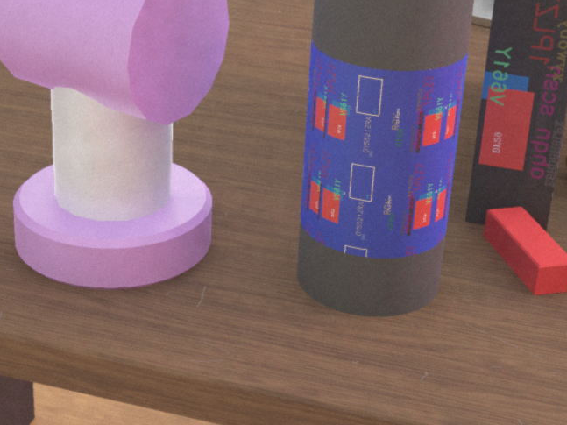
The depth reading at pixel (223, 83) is 102.4 cm.
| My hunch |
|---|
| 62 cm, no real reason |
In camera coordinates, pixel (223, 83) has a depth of 102.4 cm.
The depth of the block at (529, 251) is 74.9 cm.
